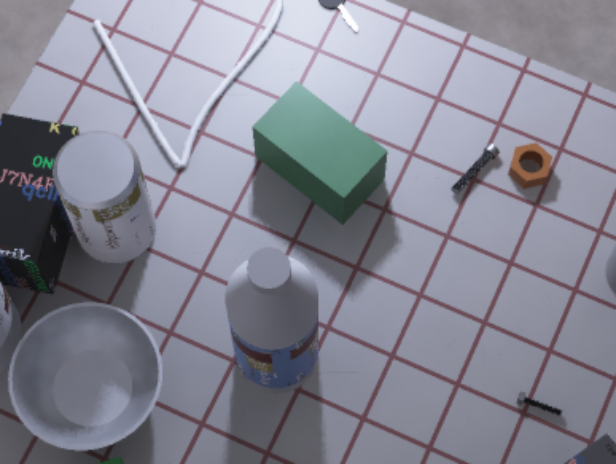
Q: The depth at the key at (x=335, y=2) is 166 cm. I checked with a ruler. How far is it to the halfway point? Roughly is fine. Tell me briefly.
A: It works out to 83 cm.
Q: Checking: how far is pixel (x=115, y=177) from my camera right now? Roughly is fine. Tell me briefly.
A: That's 141 cm.
